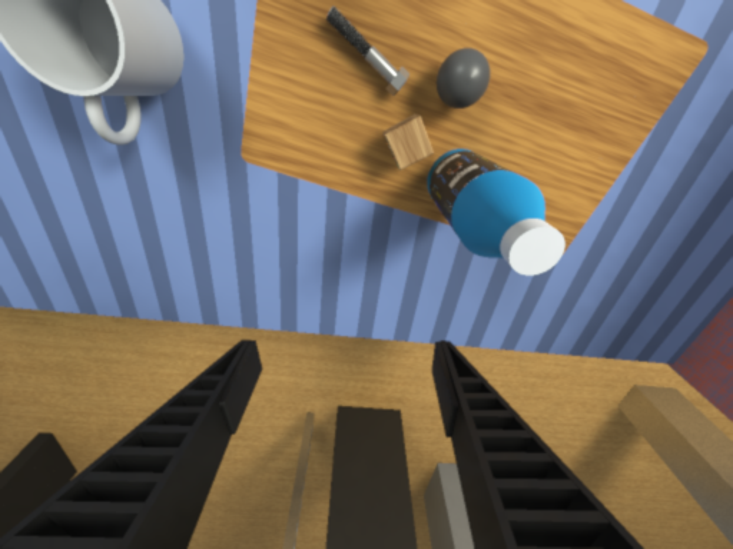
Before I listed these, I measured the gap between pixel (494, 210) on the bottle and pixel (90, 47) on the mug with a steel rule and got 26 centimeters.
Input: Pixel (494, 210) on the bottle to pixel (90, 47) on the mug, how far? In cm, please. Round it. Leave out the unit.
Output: 26
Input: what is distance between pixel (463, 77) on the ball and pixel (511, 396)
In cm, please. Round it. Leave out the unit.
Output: 116
